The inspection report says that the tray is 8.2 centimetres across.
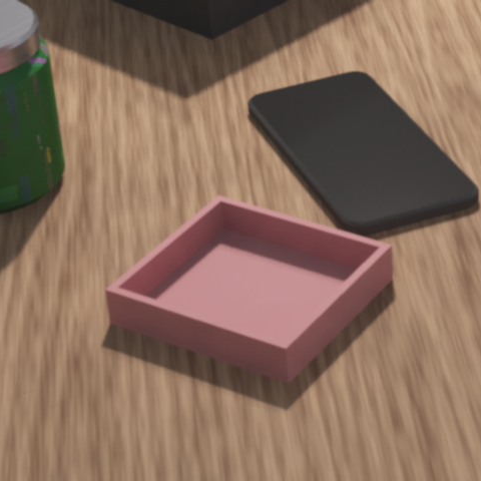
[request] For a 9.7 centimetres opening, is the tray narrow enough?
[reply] yes
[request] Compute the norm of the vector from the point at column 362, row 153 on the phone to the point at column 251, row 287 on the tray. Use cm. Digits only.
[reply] 9.9
